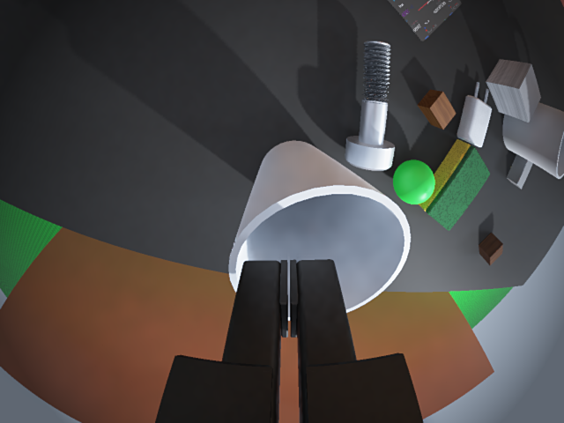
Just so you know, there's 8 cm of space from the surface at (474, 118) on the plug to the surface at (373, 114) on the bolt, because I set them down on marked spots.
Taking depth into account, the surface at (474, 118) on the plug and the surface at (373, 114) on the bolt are 8 cm apart.
